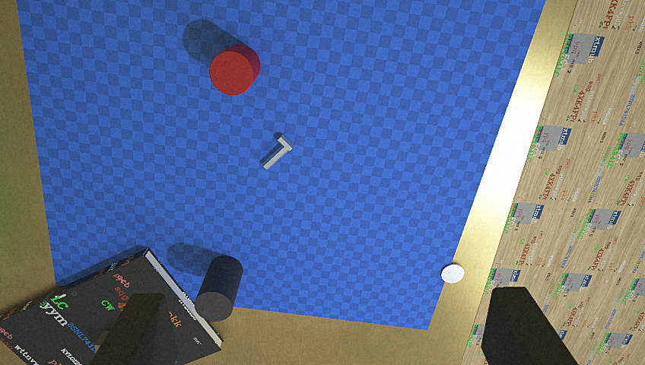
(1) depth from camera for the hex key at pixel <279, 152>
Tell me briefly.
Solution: 38.4 centimeters or so.
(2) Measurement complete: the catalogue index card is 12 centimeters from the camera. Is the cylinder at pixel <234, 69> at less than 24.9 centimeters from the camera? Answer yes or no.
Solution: No
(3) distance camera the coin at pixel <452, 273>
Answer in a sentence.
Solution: It's about 45 centimeters away.
